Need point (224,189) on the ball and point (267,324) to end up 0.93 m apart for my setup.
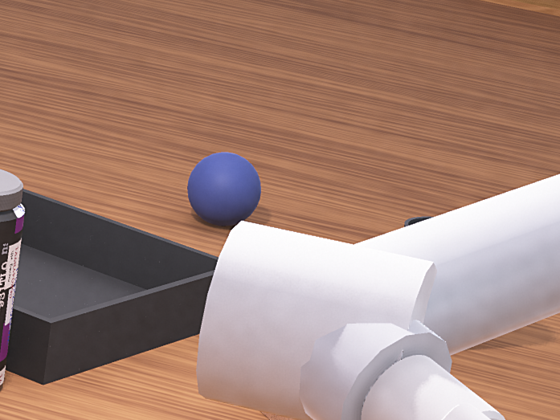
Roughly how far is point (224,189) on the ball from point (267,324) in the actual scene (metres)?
Looks like 0.82 m.
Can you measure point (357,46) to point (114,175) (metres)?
roughly 0.78 m
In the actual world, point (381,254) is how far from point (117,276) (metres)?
Estimated: 0.65 m.
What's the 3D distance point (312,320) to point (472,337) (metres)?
0.13 m
